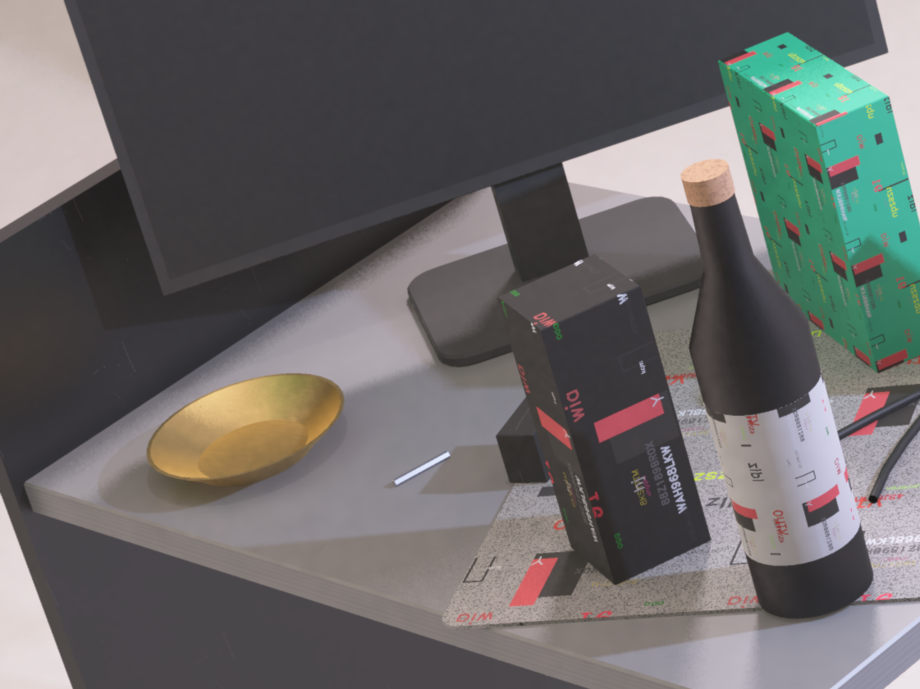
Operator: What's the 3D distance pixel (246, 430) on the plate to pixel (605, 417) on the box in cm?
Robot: 46 cm
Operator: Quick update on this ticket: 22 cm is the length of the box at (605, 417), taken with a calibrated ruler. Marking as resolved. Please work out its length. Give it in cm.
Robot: 22 cm
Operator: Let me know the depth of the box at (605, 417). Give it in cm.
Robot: 274 cm
